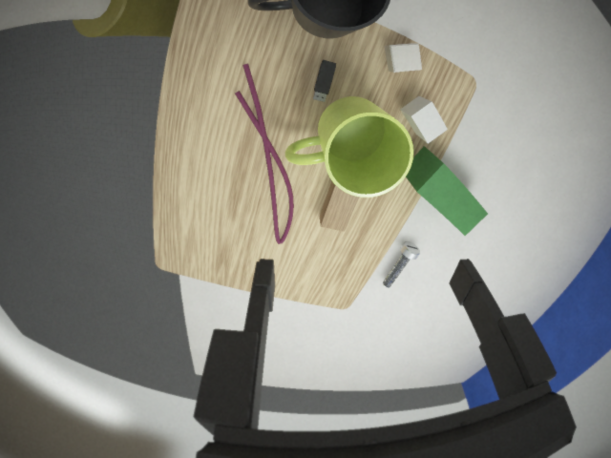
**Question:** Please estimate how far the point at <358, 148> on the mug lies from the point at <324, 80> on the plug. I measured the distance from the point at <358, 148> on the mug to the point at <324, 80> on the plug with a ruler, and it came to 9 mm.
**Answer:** 9 mm can't be right. It looks like about 9 centimetres.

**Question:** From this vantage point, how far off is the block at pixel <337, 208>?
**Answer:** Approx. 33.1 centimetres

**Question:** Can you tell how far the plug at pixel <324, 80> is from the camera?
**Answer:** Approx. 25.1 centimetres

